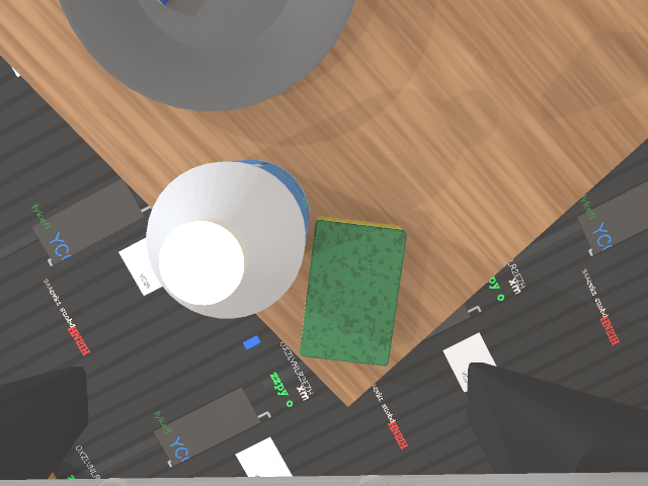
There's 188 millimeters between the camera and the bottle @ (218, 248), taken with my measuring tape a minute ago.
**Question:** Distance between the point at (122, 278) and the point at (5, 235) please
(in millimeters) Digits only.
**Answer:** 69

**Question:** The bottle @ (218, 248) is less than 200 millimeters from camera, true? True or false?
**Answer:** True.

